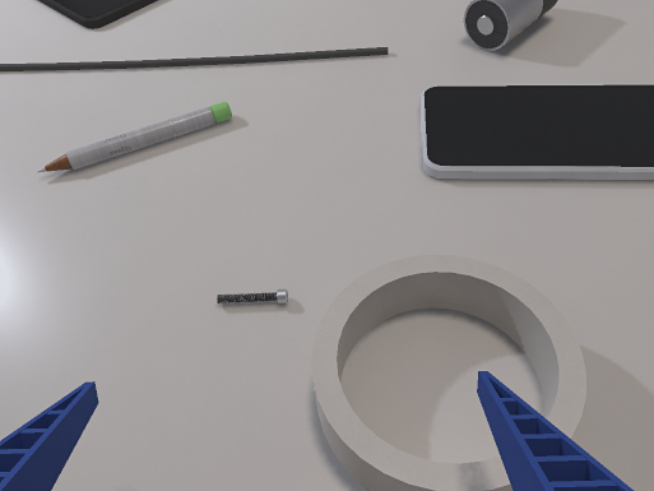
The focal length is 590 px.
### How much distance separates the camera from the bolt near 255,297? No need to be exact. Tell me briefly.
About 0.25 m.

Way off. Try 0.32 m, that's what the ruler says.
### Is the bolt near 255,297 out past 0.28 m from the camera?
yes

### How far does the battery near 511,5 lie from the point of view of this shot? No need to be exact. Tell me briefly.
0.45 m.

